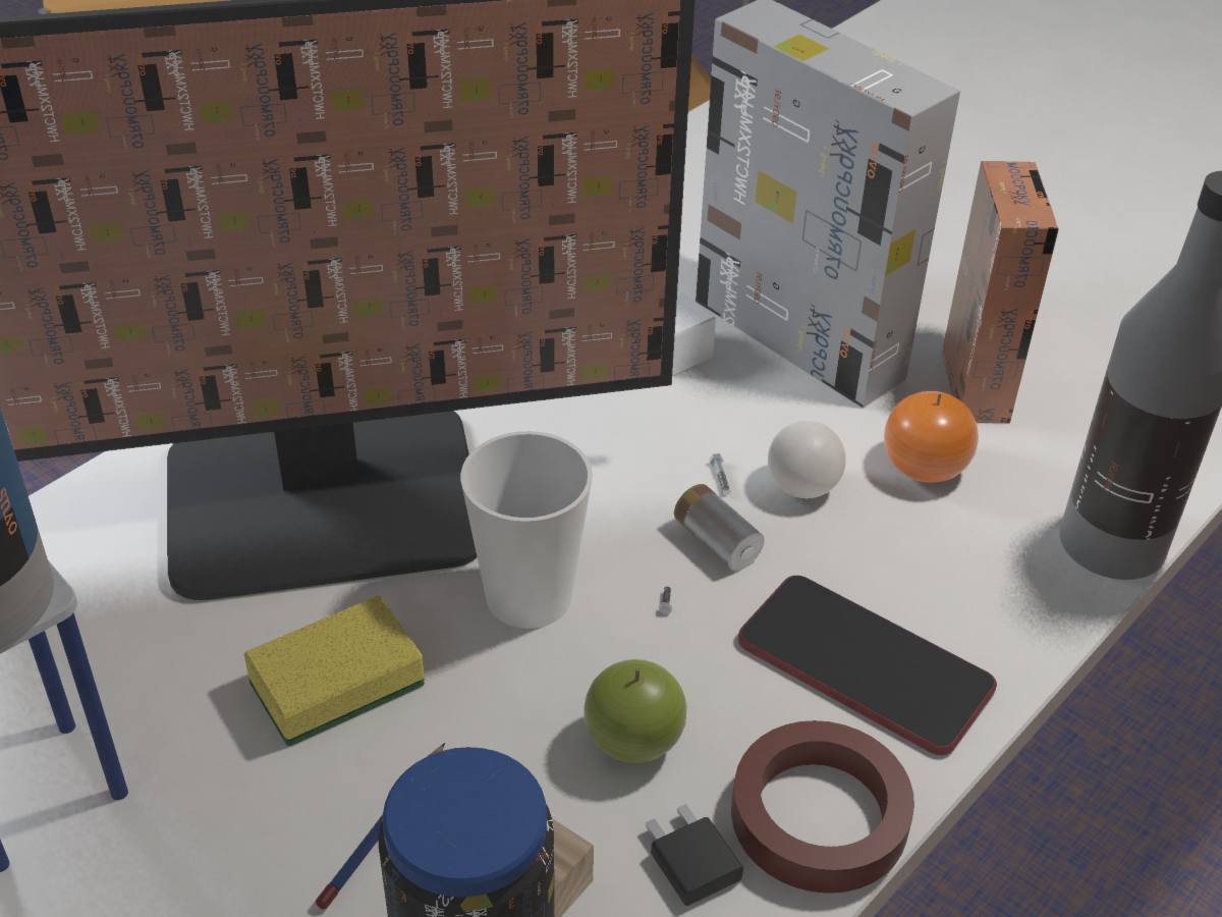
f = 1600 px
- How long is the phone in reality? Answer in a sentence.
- The longest visible dimension of the phone is 159mm.
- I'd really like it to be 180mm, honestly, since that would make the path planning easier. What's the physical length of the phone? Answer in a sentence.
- The overall length of the phone works out to 159mm.
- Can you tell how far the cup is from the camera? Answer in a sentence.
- The cup sits 1016mm from the camera.
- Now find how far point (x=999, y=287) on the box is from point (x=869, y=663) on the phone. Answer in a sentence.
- A straight line from point (x=869, y=663) on the phone to point (x=999, y=287) on the box would be 300mm long.
